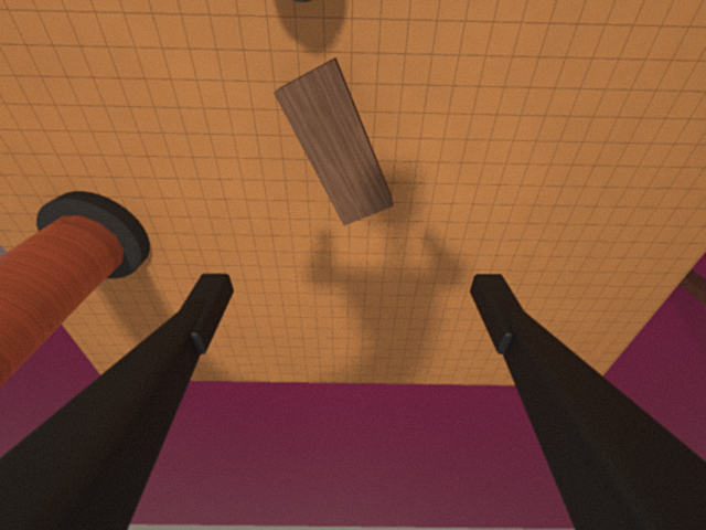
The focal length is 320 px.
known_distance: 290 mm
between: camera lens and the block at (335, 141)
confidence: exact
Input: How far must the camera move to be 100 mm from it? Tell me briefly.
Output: It works out to 190 mm.
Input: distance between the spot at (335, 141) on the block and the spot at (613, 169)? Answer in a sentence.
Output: The Euclidean distance from the spot at (335, 141) on the block to the spot at (613, 169) measures 296 mm.
